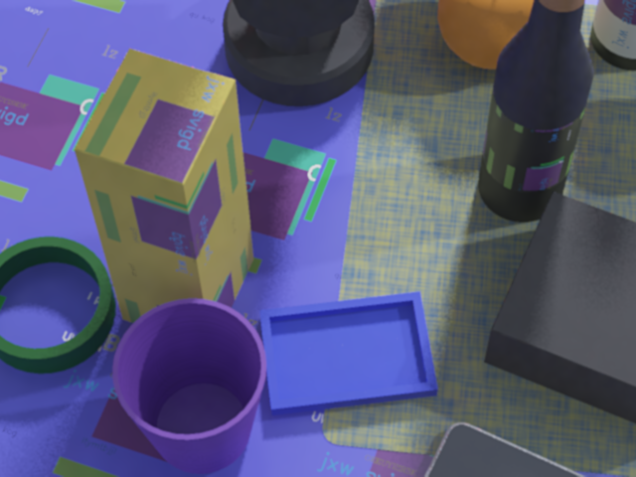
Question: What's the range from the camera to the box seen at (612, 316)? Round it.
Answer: 92 centimeters

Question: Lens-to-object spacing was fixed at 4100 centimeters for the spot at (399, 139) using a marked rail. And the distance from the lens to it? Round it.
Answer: About 105 centimeters, going by the photo. Is 4100 centimeters a typo?

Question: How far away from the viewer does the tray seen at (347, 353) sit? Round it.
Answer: 96 centimeters

